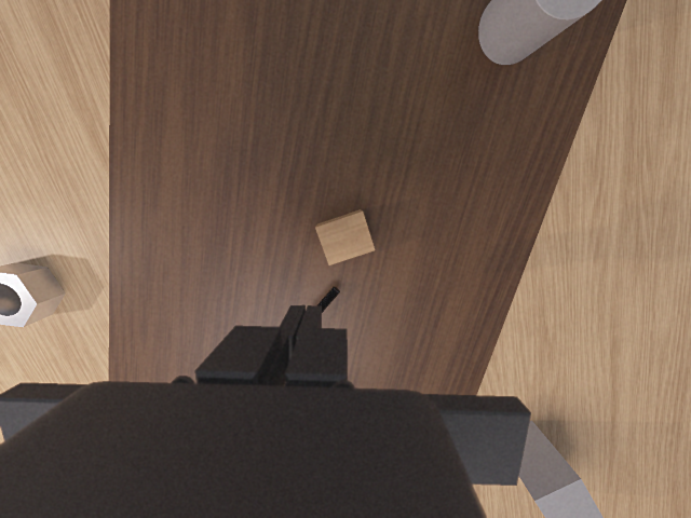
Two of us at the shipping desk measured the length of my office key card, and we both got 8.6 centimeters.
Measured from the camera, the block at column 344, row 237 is 14.9 centimeters away.
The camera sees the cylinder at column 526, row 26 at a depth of 11.5 centimeters.
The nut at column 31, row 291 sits 15.4 centimeters from the camera.
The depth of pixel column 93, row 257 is 16.5 centimeters.
